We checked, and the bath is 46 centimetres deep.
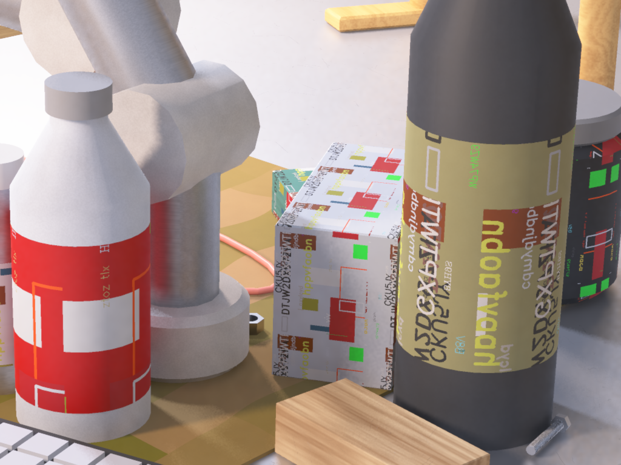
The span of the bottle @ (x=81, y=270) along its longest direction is 17 centimetres.
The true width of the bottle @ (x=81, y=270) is 6 centimetres.
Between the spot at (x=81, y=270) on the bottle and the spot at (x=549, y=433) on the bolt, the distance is 23 centimetres.
